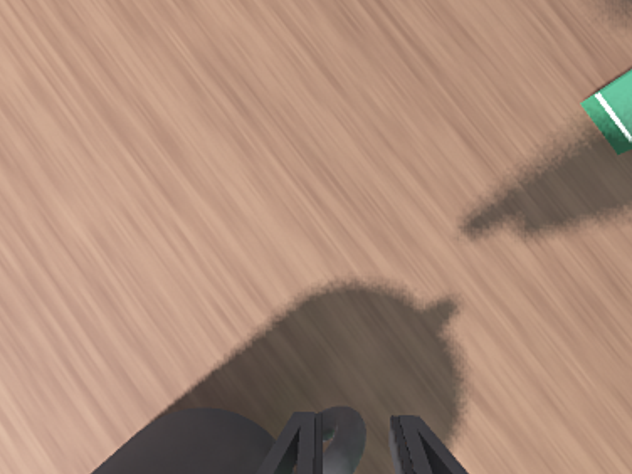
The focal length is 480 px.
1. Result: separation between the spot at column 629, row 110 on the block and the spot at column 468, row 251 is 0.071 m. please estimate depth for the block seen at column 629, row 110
0.158 m.
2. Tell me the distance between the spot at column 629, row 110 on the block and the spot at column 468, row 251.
It comes to 0.071 m.
